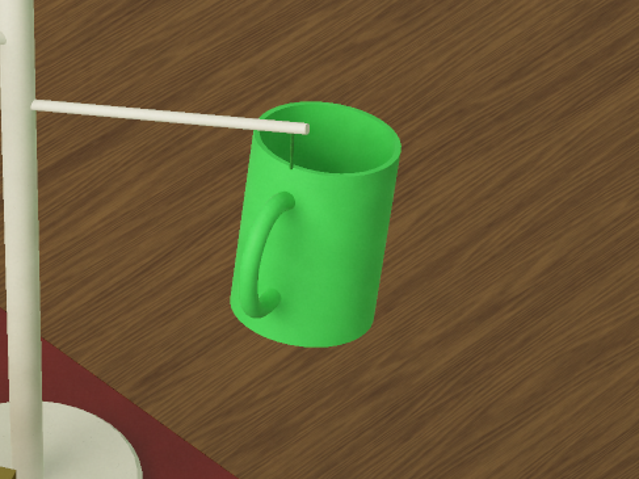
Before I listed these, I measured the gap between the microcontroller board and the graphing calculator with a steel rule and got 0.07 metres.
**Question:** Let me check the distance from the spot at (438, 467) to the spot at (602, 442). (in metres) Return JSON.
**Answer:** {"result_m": 0.14}

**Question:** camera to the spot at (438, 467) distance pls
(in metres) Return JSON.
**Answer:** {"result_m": 3.45}

